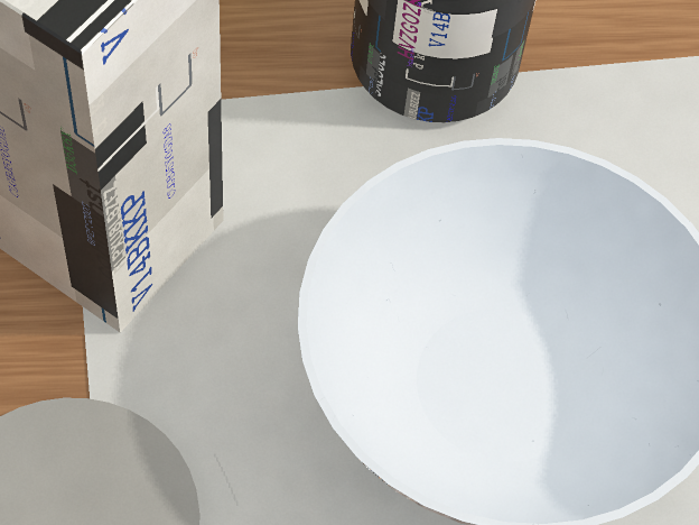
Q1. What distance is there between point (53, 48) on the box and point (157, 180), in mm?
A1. ~97 mm

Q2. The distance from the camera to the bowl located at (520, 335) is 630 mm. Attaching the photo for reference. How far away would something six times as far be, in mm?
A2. 3780 mm

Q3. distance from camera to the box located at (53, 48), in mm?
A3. ~484 mm

